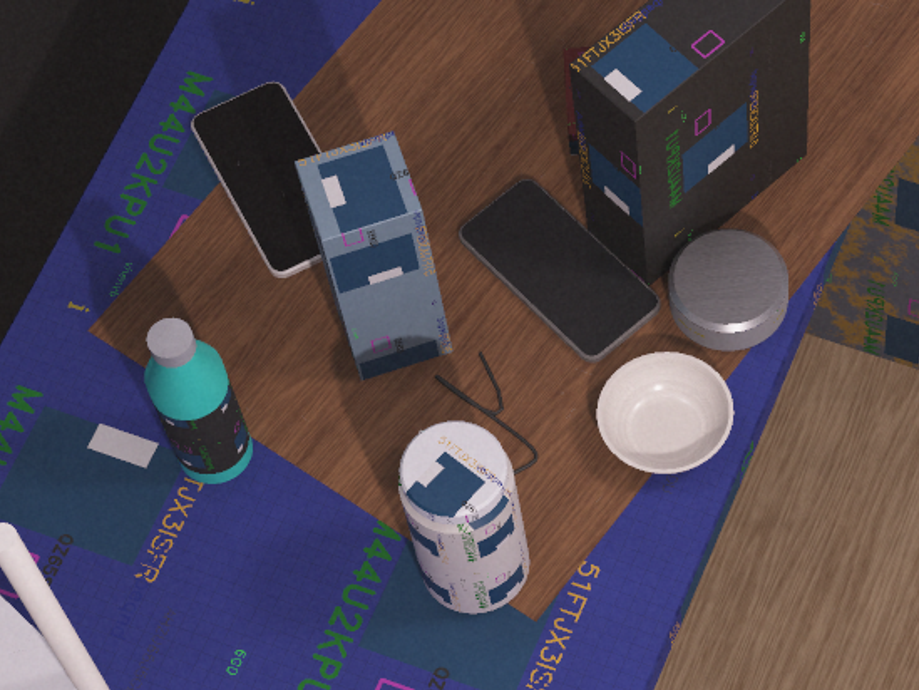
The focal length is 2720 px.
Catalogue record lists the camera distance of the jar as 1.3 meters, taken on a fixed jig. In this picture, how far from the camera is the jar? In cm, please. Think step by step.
Depth = 130.0 cm (your figure)
There's nothing to calculate: the depth is 130.0 cm.
